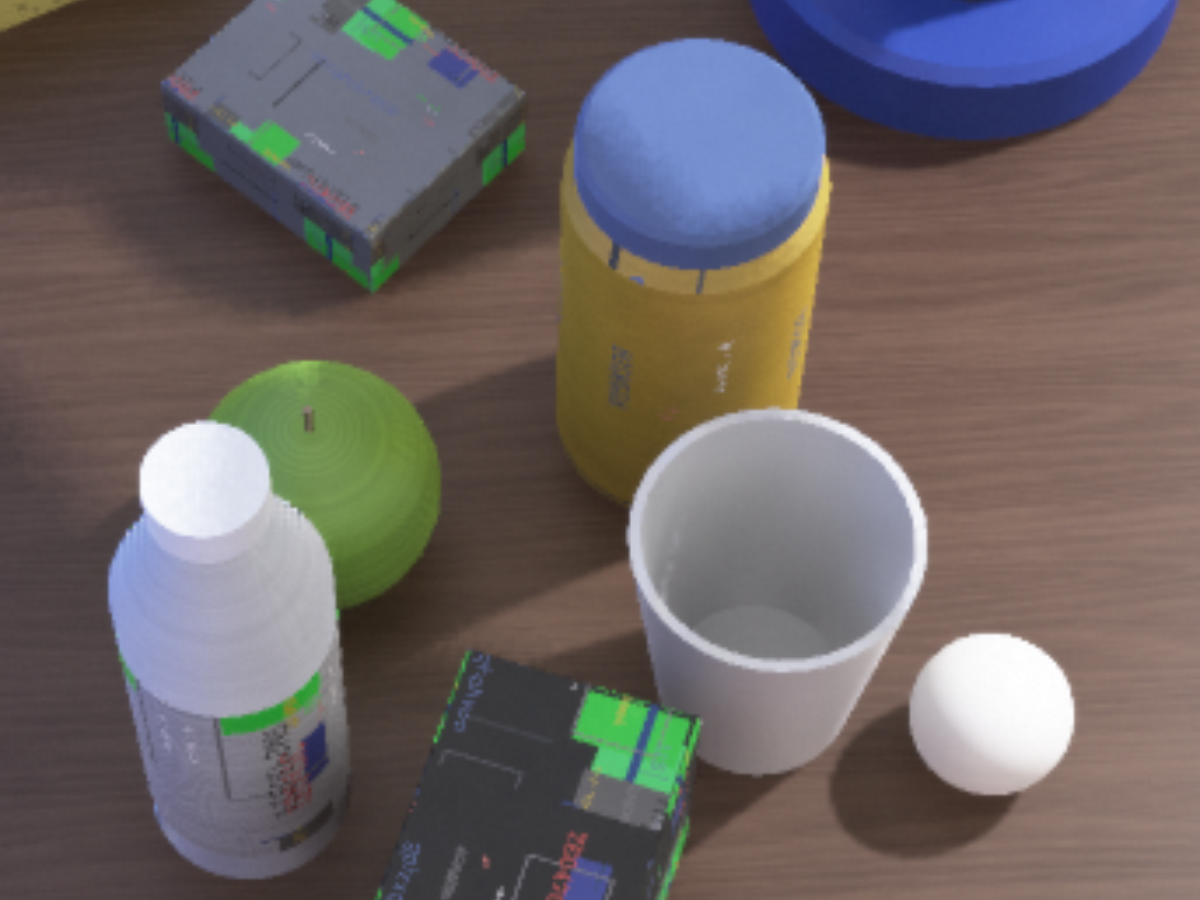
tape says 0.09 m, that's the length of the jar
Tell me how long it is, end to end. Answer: 0.09 m
